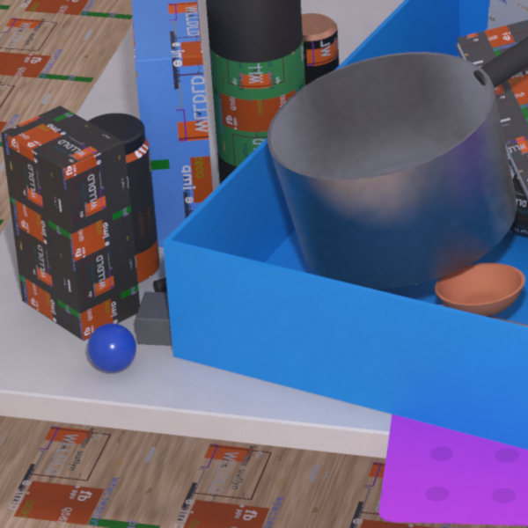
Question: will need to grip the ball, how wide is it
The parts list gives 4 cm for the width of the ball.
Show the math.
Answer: Actual span ≈ 4.0 cm (your figure)
There's nothing to calculate: the width is 4.0 cm.
